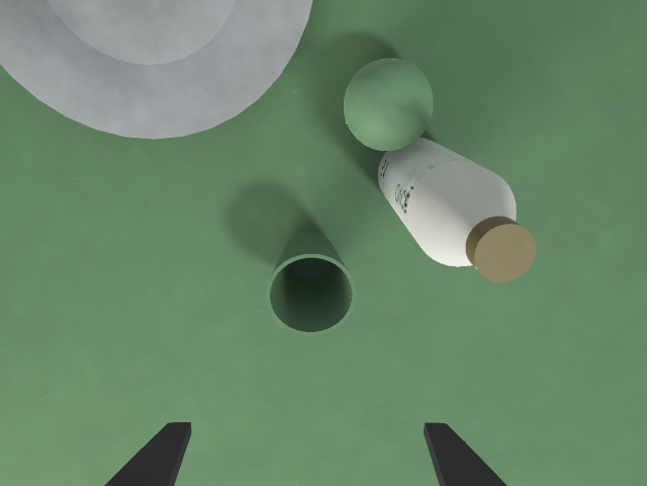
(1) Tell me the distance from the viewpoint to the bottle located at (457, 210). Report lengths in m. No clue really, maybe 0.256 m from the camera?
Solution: About 0.253 m
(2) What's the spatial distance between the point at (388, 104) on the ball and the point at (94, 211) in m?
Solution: About 0.263 m
